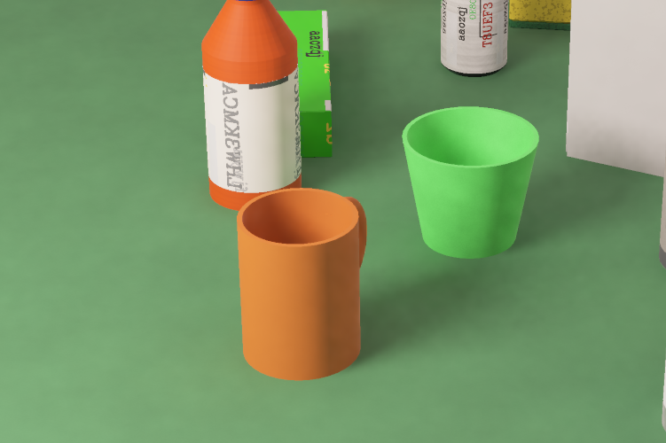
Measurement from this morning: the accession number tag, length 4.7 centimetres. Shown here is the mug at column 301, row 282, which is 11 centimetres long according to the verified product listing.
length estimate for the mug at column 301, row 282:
11 centimetres
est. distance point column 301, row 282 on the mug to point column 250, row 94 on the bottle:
20.3 centimetres
